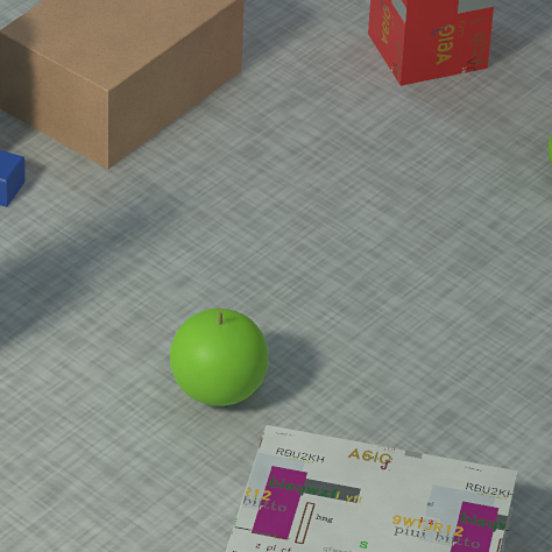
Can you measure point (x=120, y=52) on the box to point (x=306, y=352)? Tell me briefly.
My estimate is 0.29 metres.

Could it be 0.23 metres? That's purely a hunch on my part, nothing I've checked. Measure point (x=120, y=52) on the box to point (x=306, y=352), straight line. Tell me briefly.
0.29 metres

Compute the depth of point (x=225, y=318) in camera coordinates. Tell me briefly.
Close to 2.07 metres.

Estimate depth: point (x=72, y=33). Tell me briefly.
Somewhere near 2.28 metres.

